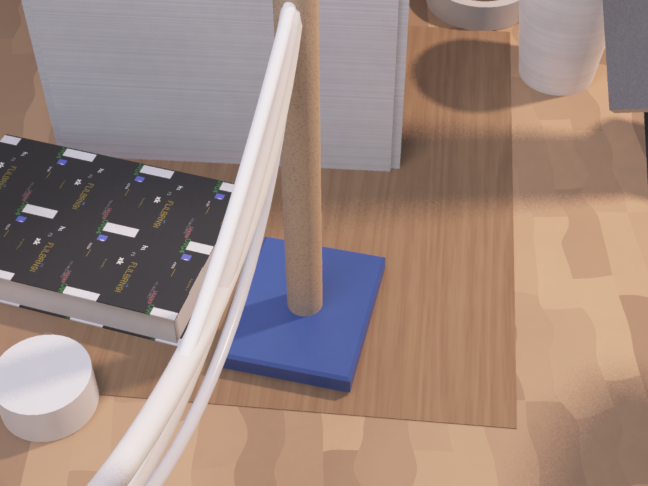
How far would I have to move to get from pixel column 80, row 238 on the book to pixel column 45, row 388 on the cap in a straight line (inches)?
4.8 in.
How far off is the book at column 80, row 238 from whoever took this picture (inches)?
28.6 in.
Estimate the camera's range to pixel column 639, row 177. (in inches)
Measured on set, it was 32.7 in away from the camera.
32.7 in.
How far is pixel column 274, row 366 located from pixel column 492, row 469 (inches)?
5.9 in.
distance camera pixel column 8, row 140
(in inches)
32.3 in.
